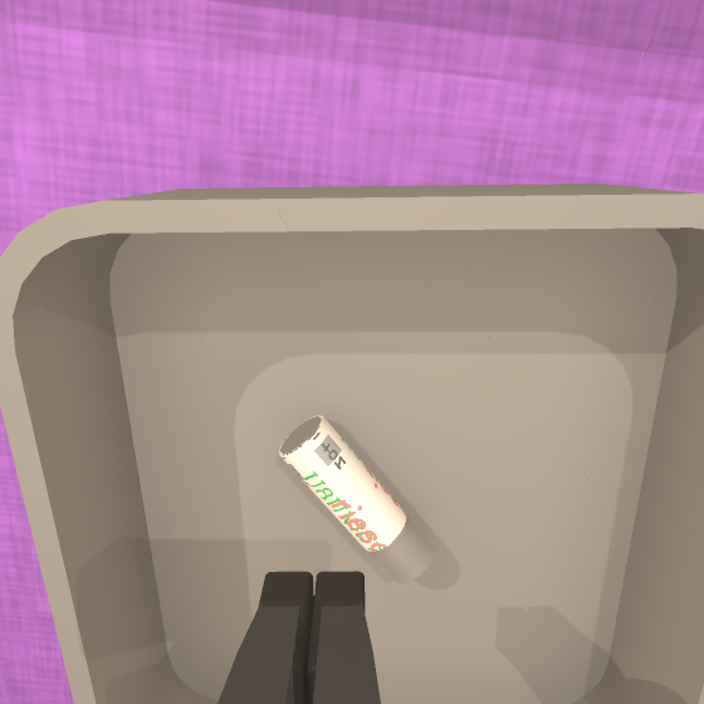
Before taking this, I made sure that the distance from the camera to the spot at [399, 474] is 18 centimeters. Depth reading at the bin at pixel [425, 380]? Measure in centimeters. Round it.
17 centimeters from the camera.

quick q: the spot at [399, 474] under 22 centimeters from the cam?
yes

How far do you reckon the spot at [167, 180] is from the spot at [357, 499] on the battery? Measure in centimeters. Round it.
I get 11 centimeters.

